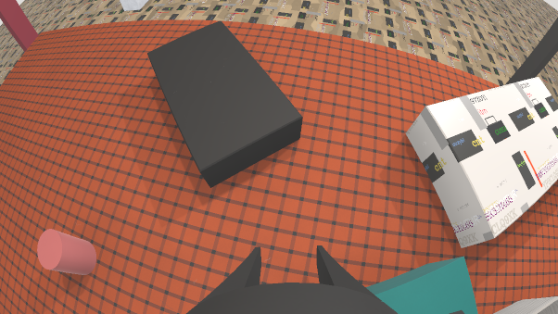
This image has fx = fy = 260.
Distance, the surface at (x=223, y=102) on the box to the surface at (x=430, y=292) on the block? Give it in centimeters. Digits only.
16.6
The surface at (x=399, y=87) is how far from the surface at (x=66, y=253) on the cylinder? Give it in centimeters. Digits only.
28.7
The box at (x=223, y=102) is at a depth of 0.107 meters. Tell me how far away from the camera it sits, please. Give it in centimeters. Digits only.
10.7
